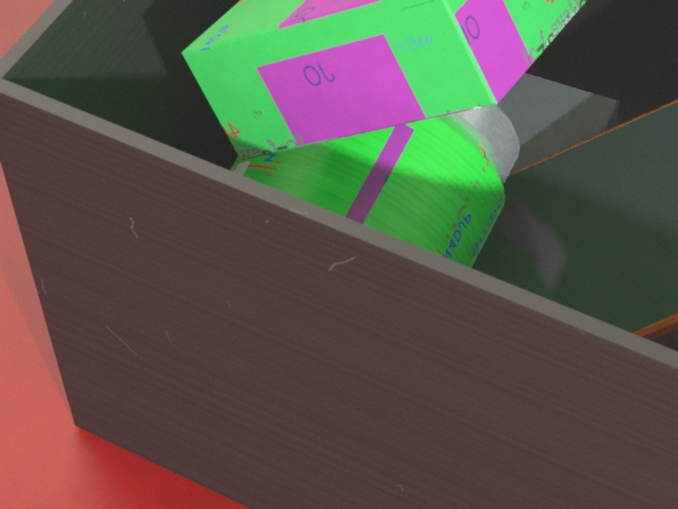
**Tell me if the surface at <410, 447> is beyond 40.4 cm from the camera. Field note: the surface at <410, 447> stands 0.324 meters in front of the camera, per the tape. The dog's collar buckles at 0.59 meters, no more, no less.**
No

